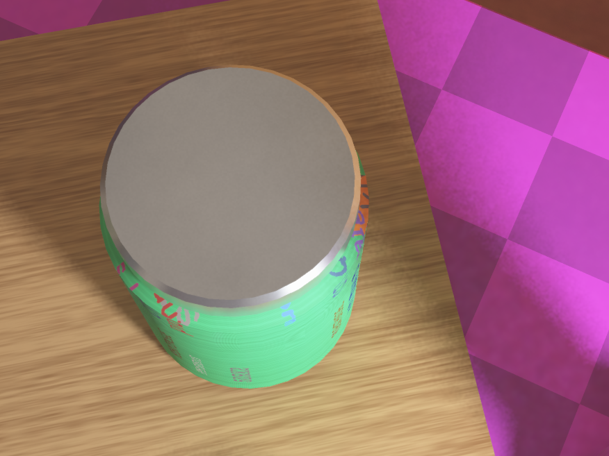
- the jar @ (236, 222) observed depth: 33cm
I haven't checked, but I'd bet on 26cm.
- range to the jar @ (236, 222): 33cm
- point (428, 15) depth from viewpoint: 49cm
